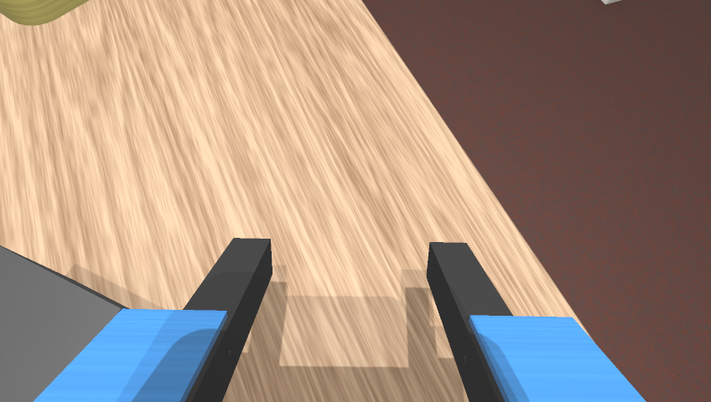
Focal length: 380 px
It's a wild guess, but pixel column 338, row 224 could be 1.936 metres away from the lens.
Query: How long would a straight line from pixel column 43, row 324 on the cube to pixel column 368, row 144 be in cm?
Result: Estimated: 14.1 cm.
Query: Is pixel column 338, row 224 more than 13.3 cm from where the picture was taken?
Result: Yep
